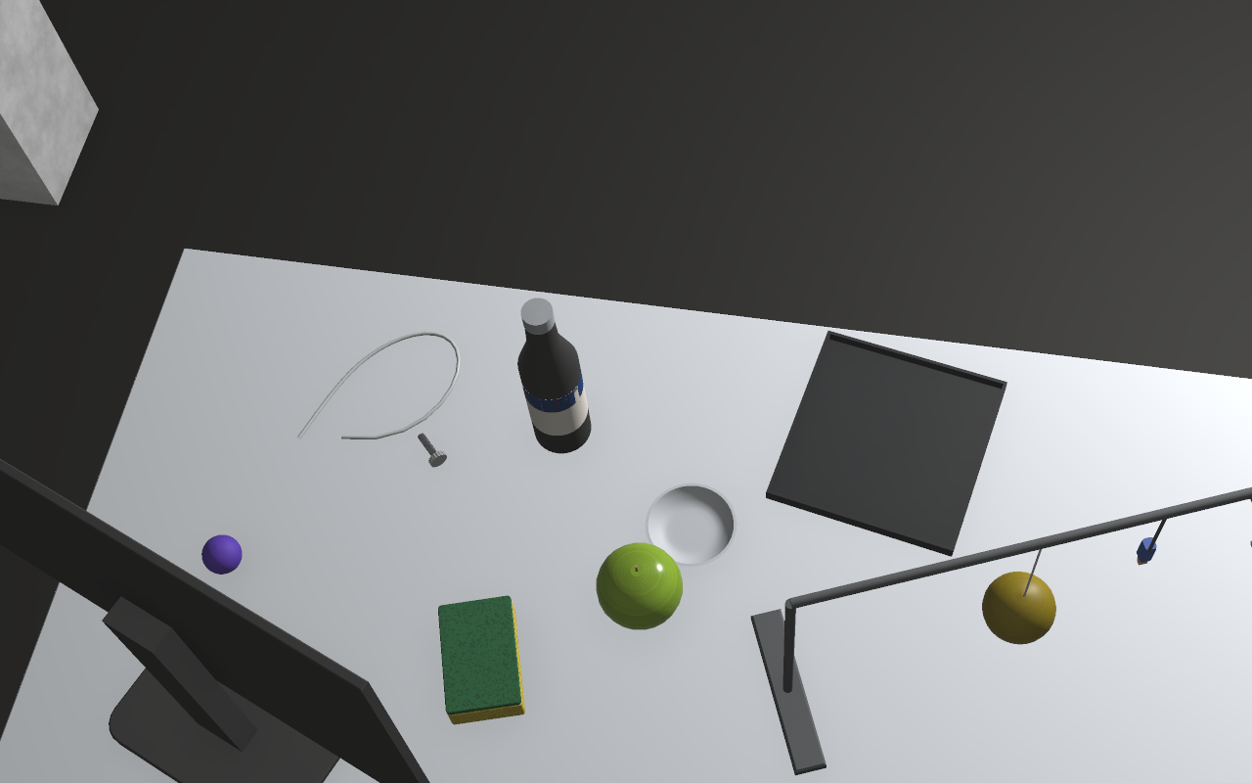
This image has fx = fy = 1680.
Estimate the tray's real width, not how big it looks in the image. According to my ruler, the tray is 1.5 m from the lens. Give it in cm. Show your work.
Depth: about 150.0 cm (your figure)
Edges: (797, 412), (979, 469)
Apparent size = sqrt((979 - 797)^2 + (469 - 412)^2) = 191 px
True size = depth * apparent size / focal length = 150.0 * 191 / 1680 = 17.1 cm
